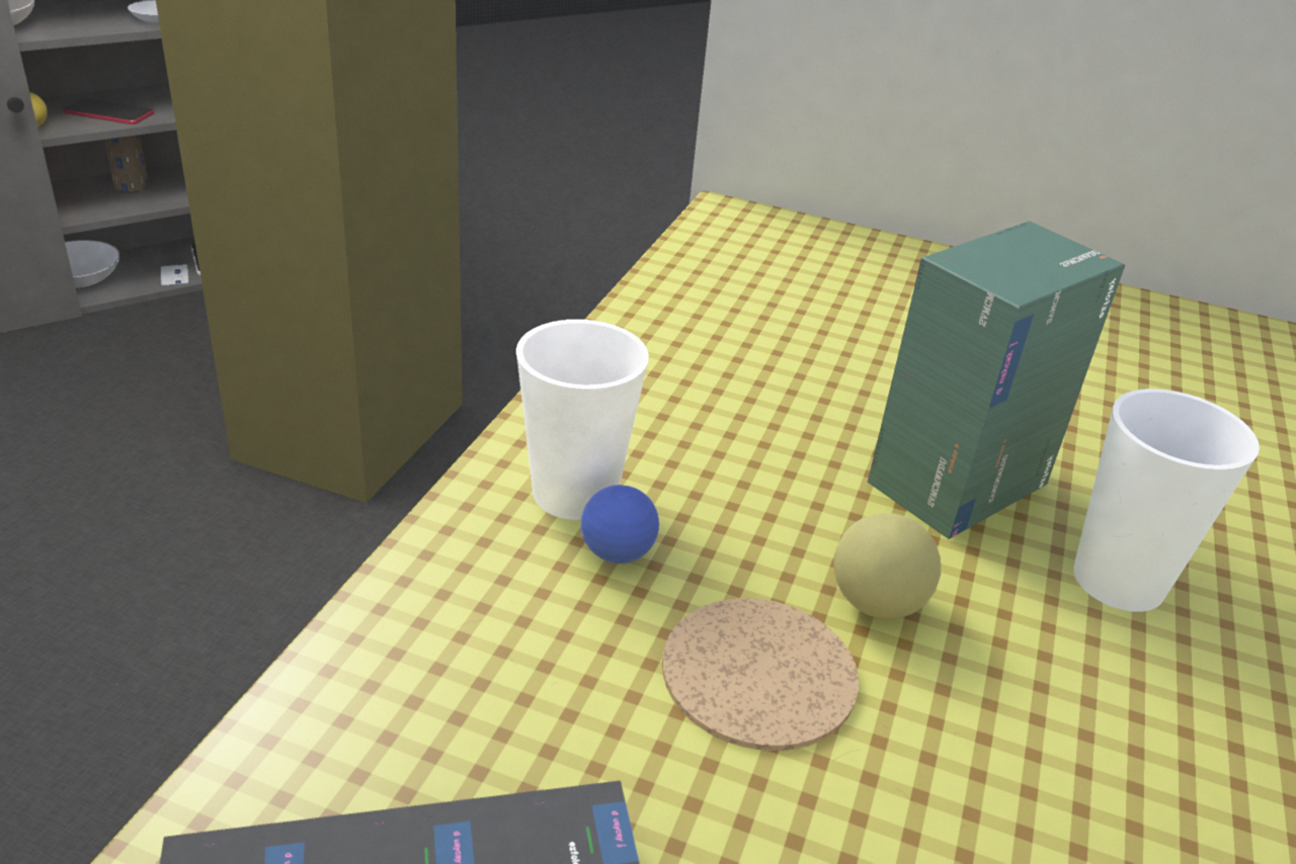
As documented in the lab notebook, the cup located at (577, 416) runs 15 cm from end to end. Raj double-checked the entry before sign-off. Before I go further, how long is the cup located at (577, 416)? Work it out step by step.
Physical span ≈ 15.0 cm (as stated)
No estimate is needed, so the answer is 15.0 cm.
